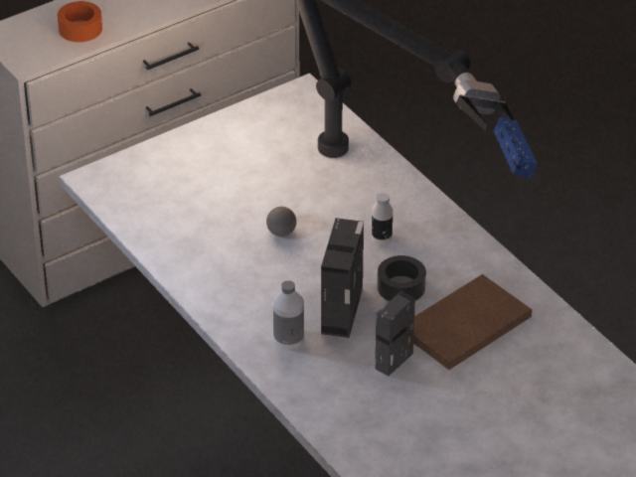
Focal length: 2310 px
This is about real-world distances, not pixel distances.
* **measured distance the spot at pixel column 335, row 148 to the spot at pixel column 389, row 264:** 0.45 m.
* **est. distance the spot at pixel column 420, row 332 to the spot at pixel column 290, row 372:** 0.31 m.
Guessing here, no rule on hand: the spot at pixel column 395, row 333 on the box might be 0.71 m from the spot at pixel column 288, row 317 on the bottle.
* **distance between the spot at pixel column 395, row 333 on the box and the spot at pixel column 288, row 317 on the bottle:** 0.24 m.
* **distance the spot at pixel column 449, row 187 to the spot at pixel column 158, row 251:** 1.48 m.
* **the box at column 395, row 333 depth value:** 4.98 m.
